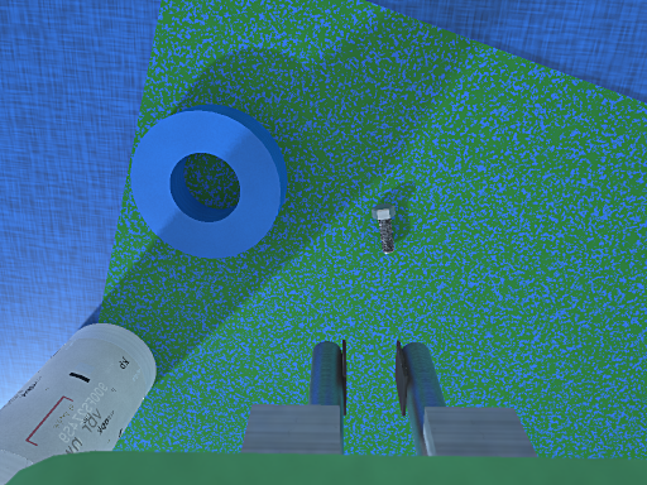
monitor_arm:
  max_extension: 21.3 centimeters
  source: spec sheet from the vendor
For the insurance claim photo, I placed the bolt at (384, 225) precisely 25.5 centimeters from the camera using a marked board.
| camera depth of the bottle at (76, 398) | 24.6 centimeters |
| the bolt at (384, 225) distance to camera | 25.5 centimeters |
